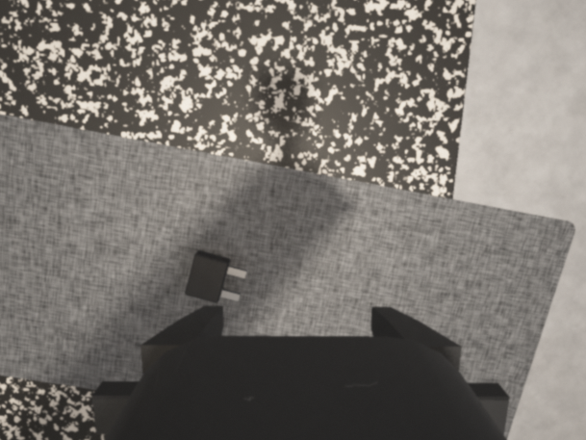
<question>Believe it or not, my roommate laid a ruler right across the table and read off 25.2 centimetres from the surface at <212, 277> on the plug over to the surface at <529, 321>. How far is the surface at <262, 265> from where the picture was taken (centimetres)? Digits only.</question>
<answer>30.1</answer>
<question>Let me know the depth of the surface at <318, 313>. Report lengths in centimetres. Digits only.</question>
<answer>30.9</answer>
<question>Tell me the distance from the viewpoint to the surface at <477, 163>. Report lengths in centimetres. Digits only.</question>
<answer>81.9</answer>
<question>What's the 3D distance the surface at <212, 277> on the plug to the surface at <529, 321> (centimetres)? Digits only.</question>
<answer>25.2</answer>
